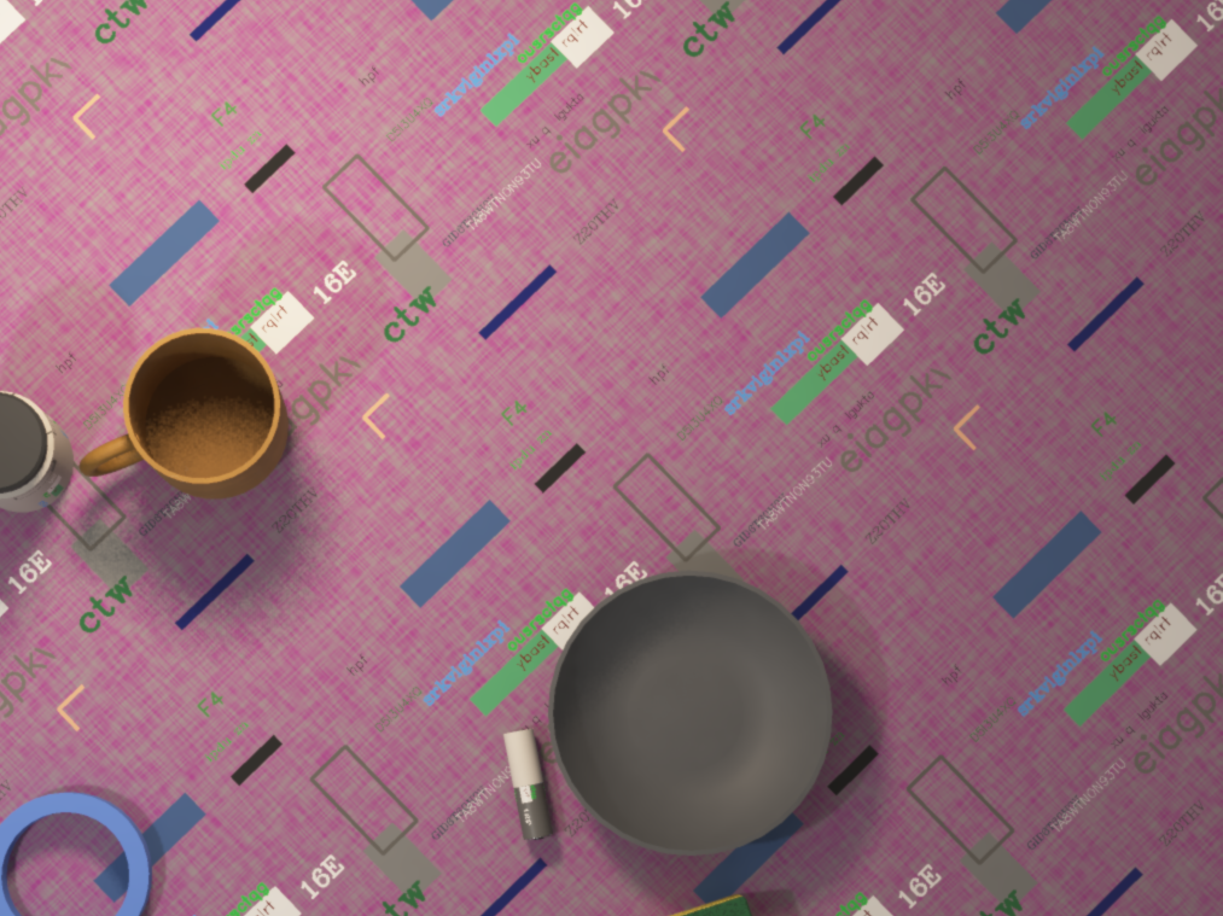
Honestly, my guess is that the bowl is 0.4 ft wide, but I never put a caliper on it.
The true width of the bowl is 0.6 ft.
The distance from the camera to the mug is 6.2 ft.
